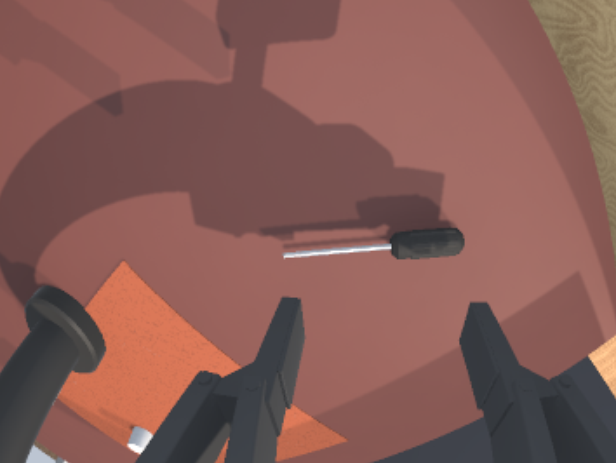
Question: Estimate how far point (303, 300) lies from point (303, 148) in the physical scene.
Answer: about 96 millimetres

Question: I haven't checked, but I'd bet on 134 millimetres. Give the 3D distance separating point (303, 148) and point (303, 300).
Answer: about 96 millimetres

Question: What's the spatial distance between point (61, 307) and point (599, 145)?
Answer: about 399 millimetres

